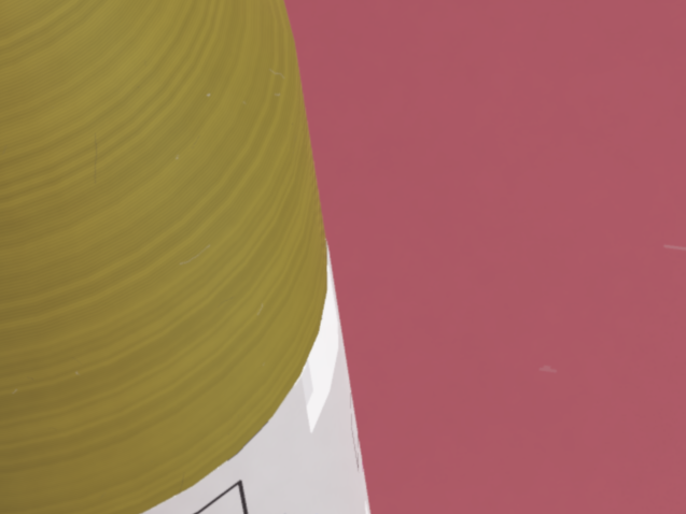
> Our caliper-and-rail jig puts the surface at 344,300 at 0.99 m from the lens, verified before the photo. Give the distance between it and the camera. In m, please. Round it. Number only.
0.99
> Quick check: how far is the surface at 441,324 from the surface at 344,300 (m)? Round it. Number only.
0.02
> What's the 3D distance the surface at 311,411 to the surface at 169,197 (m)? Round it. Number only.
0.06
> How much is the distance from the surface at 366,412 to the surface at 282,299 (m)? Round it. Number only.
0.24
